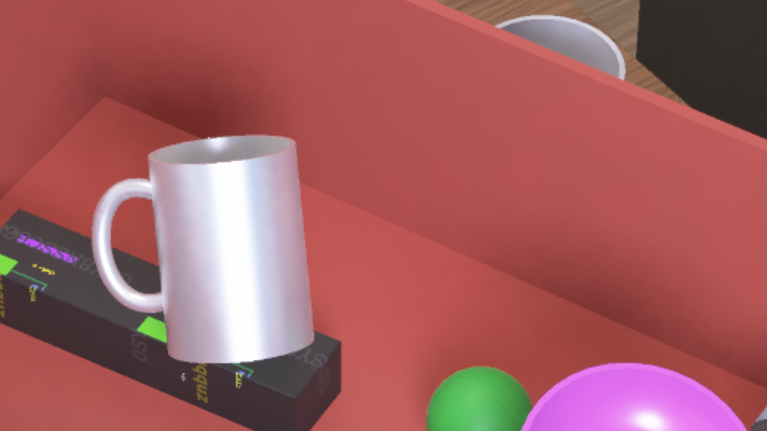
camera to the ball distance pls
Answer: 2.14 m
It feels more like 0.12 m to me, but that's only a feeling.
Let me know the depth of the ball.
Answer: 2.14 m
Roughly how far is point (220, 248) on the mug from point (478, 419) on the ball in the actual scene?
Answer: 0.16 m
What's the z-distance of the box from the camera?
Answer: 2.21 m
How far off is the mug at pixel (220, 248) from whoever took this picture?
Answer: 2.11 m
